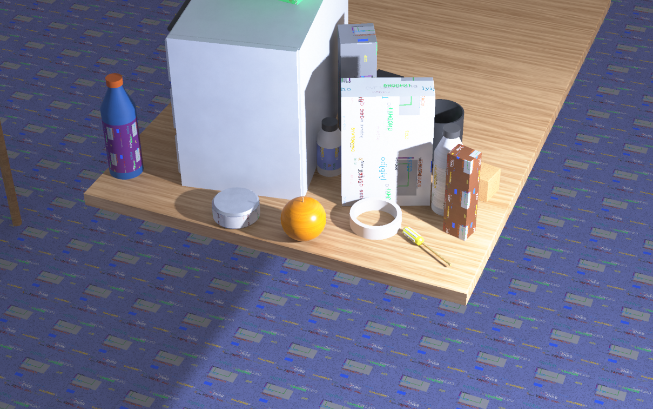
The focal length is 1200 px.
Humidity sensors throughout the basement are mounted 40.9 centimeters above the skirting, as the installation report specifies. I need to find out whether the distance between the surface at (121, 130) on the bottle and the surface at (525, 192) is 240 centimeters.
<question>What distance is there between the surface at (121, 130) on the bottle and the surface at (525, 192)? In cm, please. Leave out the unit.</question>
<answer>185</answer>
